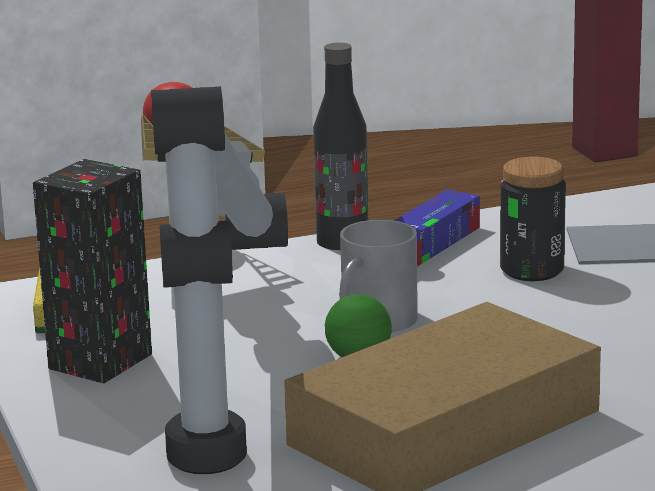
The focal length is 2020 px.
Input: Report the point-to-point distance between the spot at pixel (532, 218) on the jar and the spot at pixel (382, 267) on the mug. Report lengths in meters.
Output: 0.2
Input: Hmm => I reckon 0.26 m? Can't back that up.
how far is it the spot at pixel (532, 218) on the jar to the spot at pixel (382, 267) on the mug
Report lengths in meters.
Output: 0.2
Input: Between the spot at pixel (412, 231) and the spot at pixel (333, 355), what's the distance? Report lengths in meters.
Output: 0.16
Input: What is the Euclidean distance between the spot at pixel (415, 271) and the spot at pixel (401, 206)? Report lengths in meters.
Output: 2.28
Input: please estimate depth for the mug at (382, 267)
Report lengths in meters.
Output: 2.04
